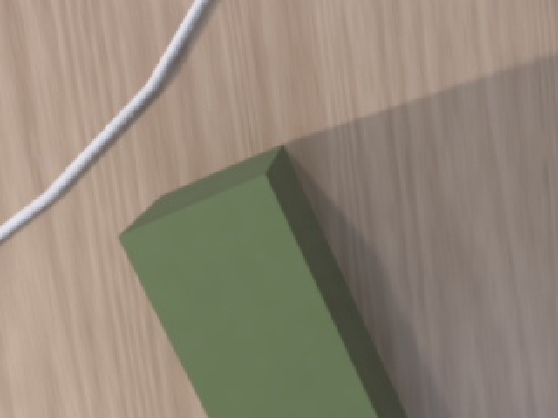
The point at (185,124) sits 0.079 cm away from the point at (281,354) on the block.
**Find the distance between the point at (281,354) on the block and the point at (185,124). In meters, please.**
Roughly 0.079 m. The 0.079 cm figure must have the wrong number or unit.

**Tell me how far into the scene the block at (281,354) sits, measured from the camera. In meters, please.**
0.227 m.

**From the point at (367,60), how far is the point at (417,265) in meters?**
0.066 m.

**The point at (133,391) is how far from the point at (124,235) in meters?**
0.081 m.

